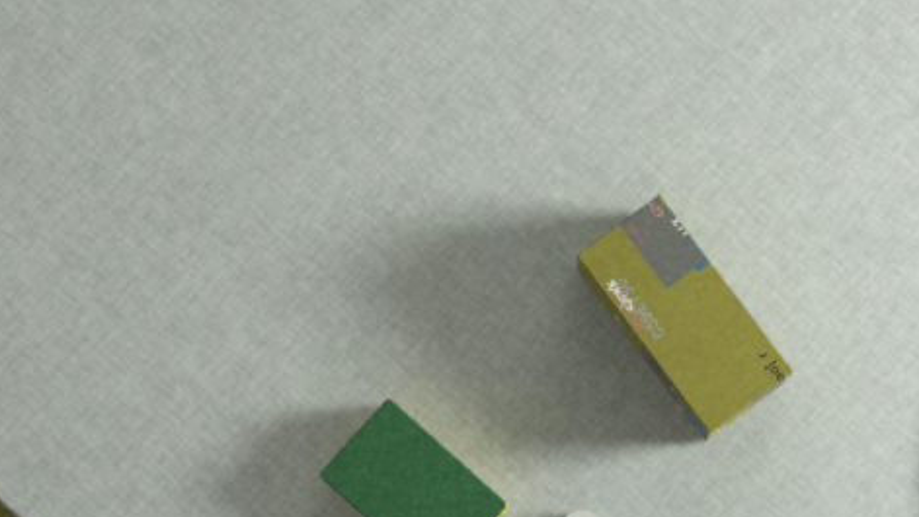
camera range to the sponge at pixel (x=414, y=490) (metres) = 1.69
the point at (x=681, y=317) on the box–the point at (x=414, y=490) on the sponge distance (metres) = 0.19
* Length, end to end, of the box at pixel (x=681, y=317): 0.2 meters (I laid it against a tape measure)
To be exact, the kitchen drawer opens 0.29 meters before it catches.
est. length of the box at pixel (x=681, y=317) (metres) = 0.2
